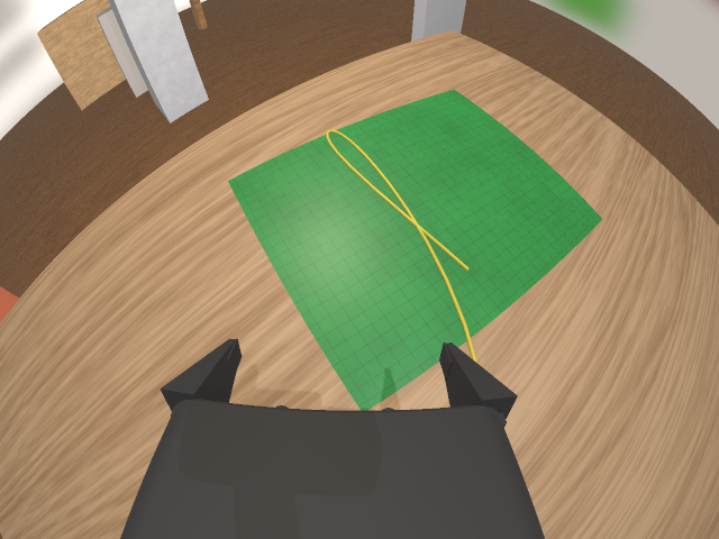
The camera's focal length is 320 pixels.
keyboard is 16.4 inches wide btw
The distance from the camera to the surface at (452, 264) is 11.9 inches.
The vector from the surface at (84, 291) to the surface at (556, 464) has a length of 21.4 inches.
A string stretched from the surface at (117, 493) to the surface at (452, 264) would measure 16.2 inches.
